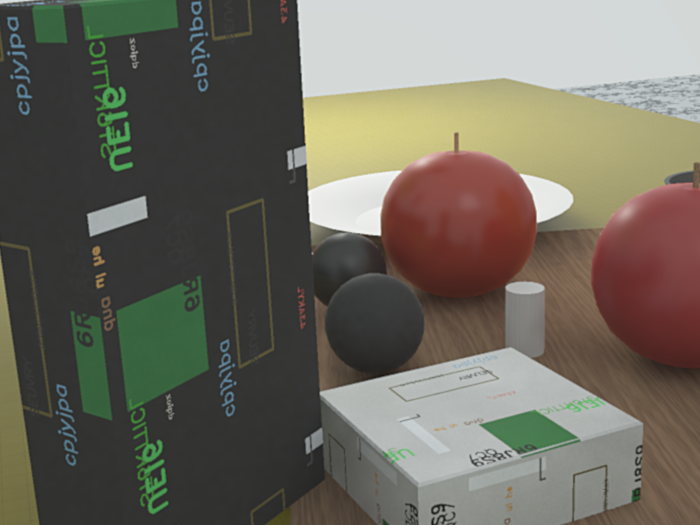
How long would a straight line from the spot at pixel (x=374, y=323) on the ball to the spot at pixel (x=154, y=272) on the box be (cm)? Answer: 16.2 cm
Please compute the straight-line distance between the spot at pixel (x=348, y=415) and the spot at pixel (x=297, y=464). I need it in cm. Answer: 2.4 cm
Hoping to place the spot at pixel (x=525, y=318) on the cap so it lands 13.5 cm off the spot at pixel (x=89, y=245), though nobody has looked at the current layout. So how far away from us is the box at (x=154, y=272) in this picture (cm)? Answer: 27.8 cm
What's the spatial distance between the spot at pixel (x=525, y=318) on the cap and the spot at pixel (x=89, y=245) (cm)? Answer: 24.2 cm
